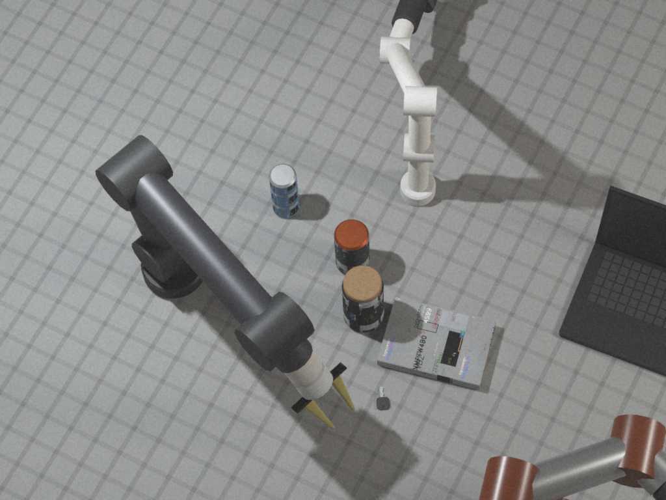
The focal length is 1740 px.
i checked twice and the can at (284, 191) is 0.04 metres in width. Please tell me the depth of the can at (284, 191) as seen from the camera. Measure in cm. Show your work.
Real span ≈ 4.0 cm (your figure)
Edges: (271, 192), (297, 189)
Span in the image = √((297 − 271)² + (192 − 189)²) = 26 px
Distance from the camera = focal length × real span ÷ span in the image = 1740 × 4.0 ÷ 26 = 267.7 cm
